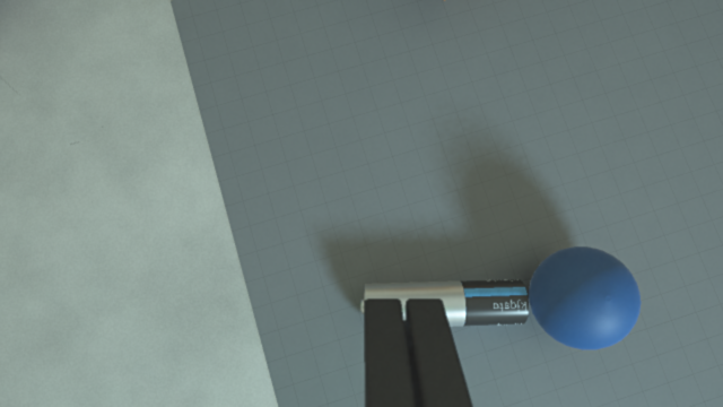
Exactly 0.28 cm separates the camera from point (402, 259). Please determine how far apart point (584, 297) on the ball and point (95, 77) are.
22.8 cm
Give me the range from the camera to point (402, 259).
That 0.28 cm doesn't fit this picture. I'd estimate 21.2 cm.
